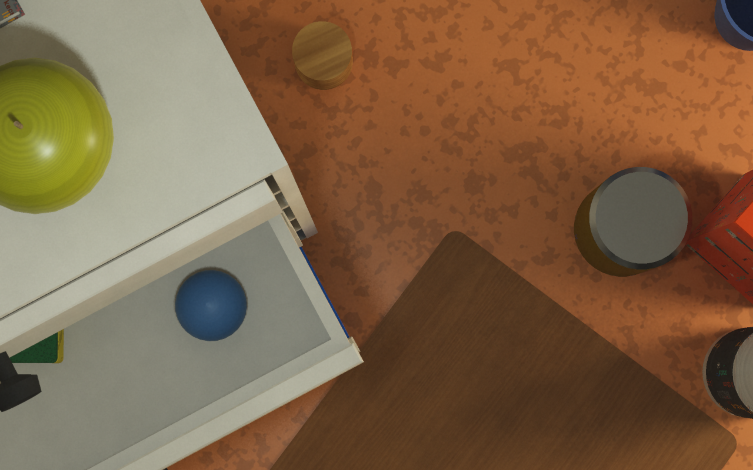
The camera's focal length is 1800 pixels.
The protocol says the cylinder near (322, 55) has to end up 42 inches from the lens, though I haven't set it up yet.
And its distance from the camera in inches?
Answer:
Around 53 inches.
